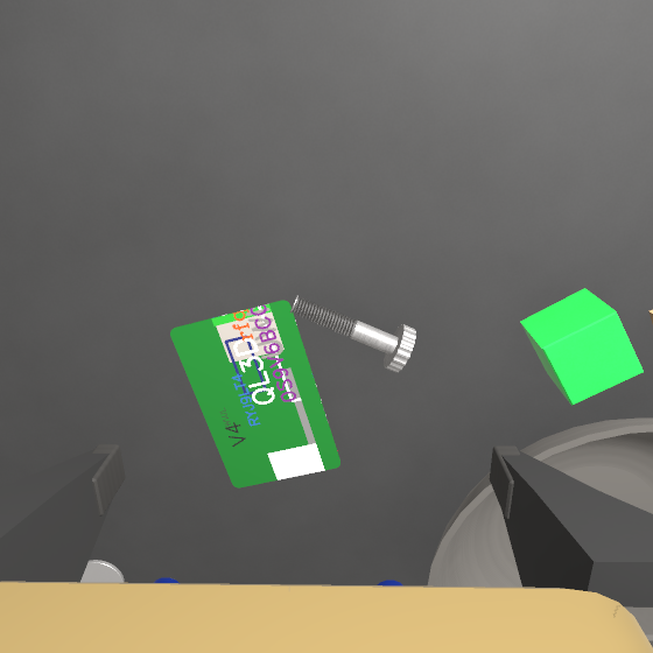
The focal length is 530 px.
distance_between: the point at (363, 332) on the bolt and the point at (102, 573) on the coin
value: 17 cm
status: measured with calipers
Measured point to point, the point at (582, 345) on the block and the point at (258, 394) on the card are 12 cm apart.
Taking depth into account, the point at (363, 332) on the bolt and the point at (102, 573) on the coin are 17 cm apart.
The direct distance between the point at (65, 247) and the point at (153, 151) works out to 5 cm.
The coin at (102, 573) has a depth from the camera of 24 cm.
